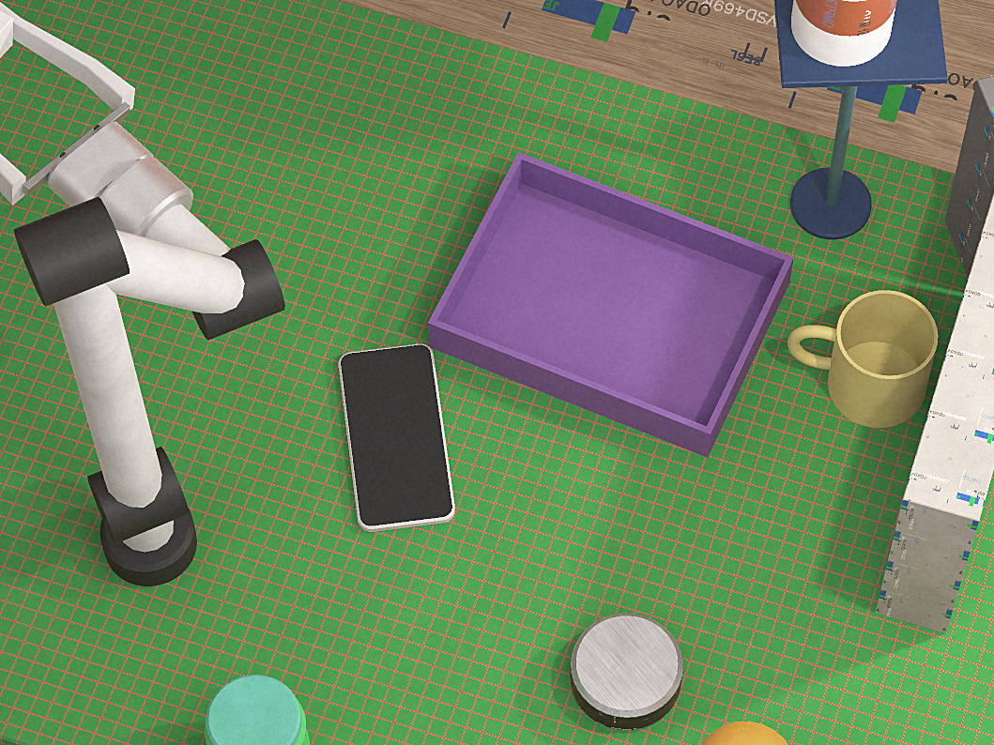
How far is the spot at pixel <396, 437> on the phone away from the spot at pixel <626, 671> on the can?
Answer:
approx. 0.28 m
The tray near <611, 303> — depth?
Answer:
approx. 2.55 m
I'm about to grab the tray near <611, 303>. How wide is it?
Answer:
approx. 0.25 m
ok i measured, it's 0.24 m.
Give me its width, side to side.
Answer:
0.24 m
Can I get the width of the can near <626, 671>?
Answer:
approx. 0.08 m
